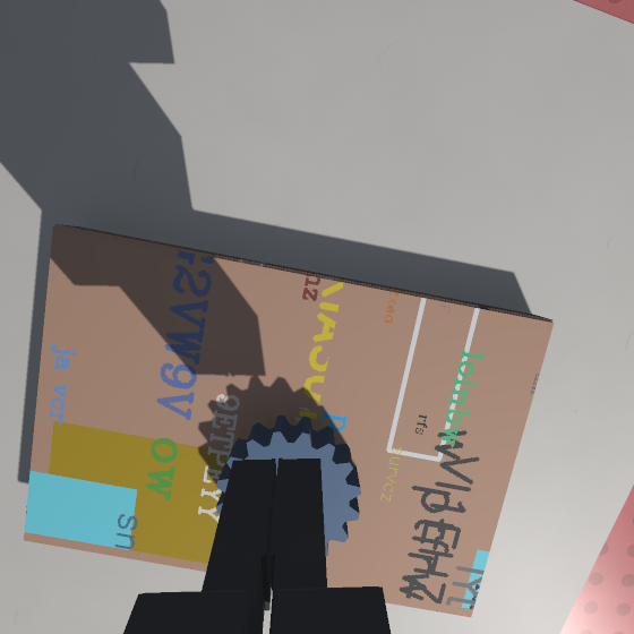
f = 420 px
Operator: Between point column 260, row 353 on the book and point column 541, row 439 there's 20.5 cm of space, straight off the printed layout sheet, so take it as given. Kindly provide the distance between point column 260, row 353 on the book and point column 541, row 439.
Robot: 20.5 cm
